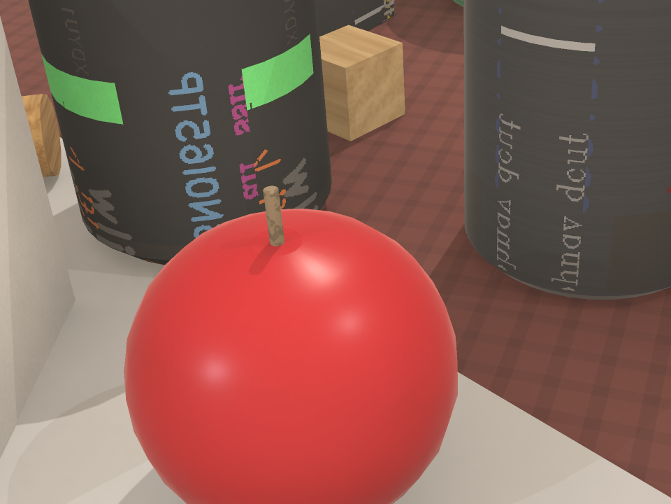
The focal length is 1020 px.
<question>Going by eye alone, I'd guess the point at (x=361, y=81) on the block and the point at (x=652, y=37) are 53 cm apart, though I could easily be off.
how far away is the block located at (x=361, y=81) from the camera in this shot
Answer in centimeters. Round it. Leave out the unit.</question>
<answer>31</answer>
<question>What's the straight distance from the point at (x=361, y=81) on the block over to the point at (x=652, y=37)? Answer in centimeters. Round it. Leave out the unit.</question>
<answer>13</answer>
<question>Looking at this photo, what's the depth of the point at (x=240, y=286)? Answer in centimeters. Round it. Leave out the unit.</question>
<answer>16</answer>
